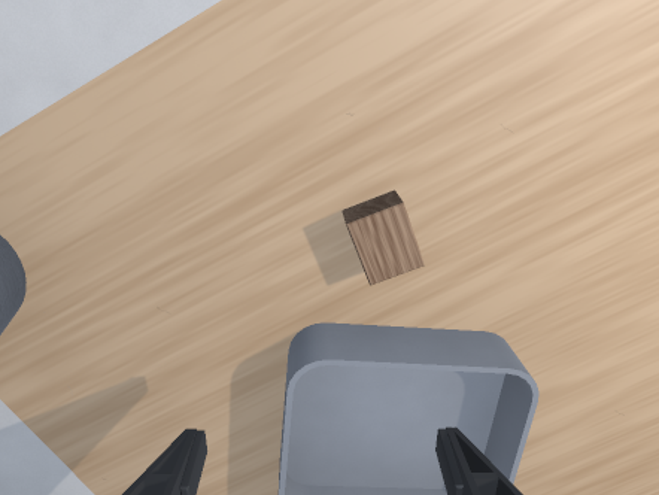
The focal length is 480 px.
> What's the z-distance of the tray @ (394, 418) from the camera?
268 millimeters
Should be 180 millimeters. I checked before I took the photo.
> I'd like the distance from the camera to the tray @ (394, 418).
180 millimeters
